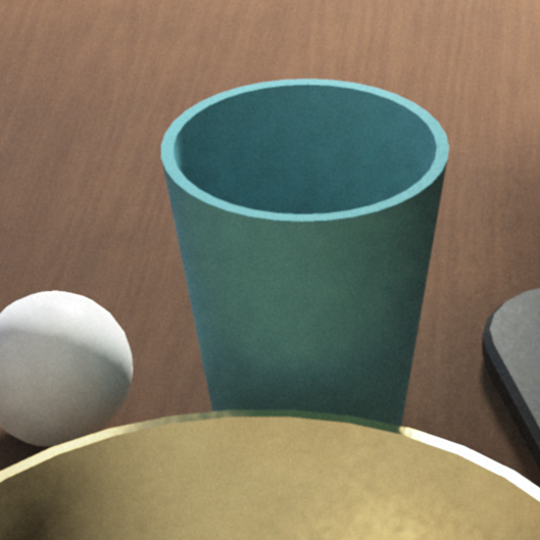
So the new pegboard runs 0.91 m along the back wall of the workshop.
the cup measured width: 0.06 m.
